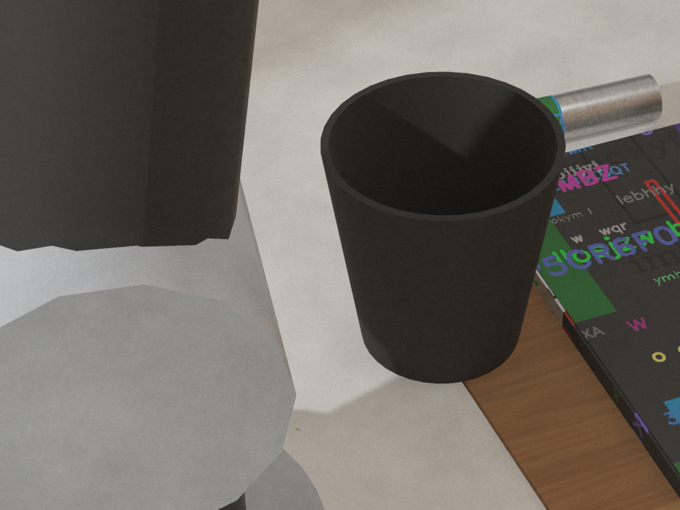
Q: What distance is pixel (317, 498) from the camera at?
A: Roughly 0.646 meters.
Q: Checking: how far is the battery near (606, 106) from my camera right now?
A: Roughly 0.835 meters.
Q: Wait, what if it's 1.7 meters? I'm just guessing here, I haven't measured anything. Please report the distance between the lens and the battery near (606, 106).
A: Roughly 0.835 meters.
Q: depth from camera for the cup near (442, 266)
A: Roughly 0.677 meters.
